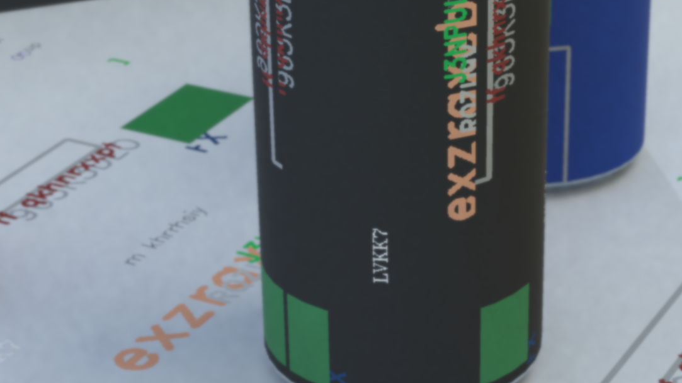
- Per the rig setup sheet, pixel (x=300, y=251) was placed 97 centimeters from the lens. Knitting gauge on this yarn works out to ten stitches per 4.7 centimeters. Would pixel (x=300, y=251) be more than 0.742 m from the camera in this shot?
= Yep
